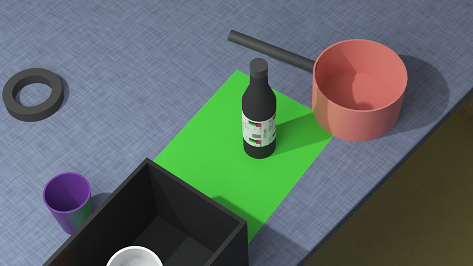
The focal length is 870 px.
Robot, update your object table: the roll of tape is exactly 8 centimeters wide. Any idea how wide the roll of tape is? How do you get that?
Actual span = 8.0 cm (as stated)
No estimate is needed, so the answer is 8.0 cm.
